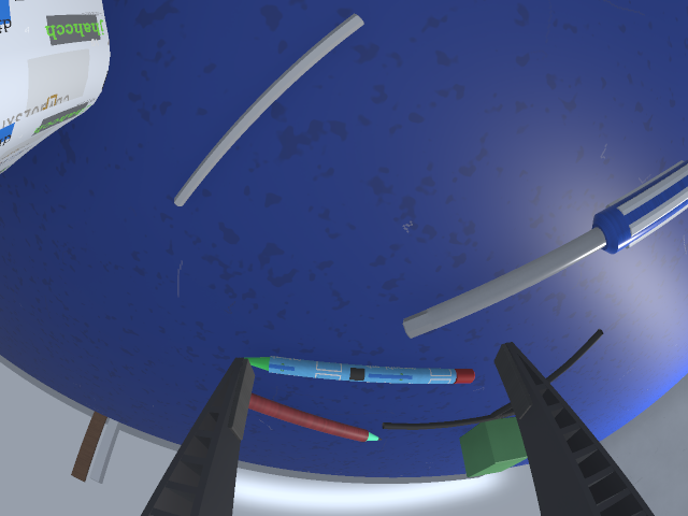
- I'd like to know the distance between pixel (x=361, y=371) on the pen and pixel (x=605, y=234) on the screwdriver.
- 11.7 cm
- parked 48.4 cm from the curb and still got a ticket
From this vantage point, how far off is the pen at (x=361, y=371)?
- 13.4 cm
